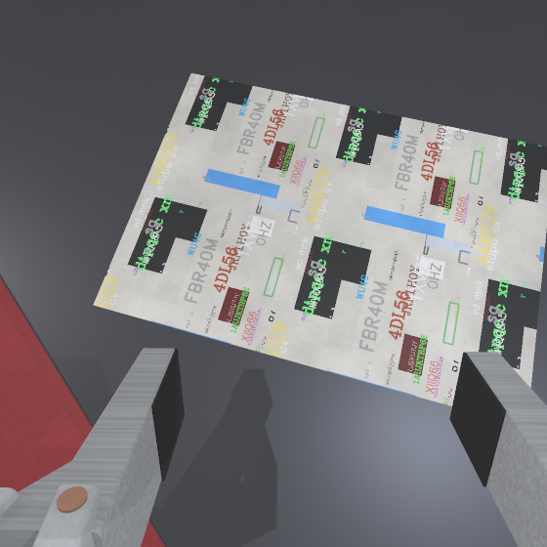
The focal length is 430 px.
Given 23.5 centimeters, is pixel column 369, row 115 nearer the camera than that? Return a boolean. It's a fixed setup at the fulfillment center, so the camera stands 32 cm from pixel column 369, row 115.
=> false
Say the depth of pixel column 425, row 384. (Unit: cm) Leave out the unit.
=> 25.8
